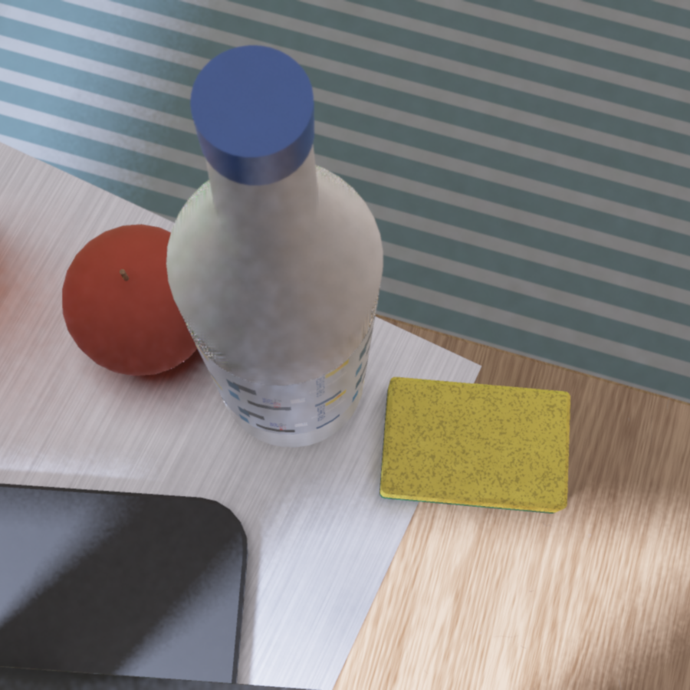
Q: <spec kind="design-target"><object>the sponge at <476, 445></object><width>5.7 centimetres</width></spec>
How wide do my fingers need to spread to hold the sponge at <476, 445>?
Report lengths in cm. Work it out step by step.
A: Distance ≈ 50.9 cm
Endpoints: (471, 506), (482, 384)
Apparent size = √((482 - 471)² + (506 - 384)²) = 122 px
Focal length ≈ 1030 px
Actual size = distance × apparent size / focal length = 50.9 × 122 / 1030 = 6.0 cm
